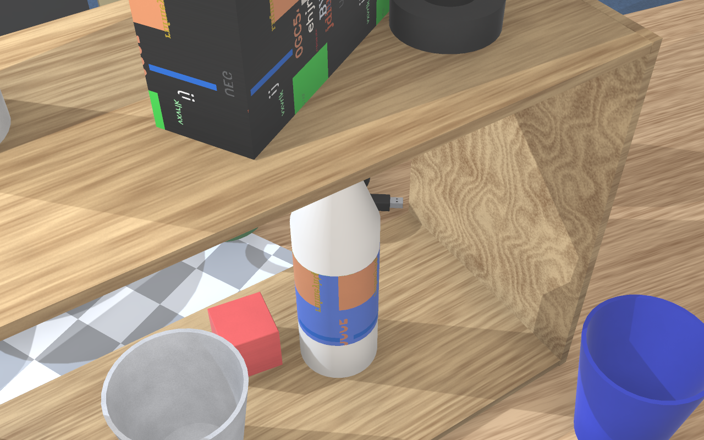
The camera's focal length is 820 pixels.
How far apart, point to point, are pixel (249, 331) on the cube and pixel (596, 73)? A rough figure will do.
Around 12 inches, point to point.
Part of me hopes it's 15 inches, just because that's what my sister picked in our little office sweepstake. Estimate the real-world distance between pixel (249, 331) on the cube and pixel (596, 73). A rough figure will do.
Estimated: 12 inches.
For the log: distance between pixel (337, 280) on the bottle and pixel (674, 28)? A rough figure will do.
Around 26 inches, point to point.
